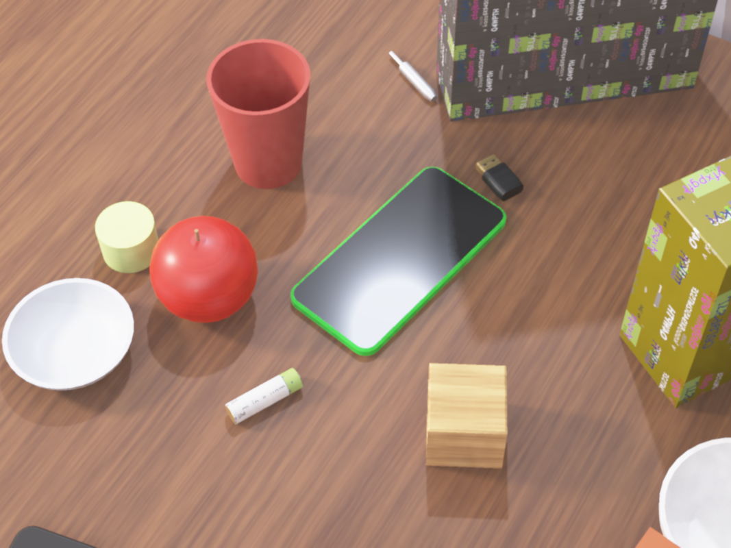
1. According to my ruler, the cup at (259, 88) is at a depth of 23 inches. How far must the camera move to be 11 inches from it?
12 inches
